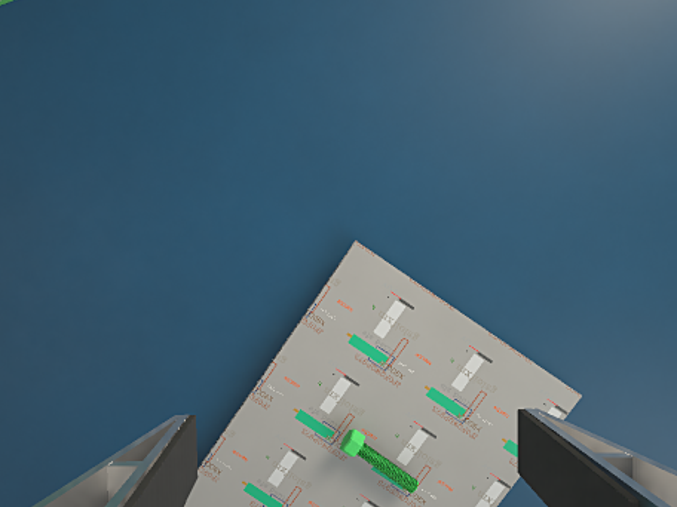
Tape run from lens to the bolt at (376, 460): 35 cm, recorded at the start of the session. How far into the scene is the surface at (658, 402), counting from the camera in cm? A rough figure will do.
~38 cm
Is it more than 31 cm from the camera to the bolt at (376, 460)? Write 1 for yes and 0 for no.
1
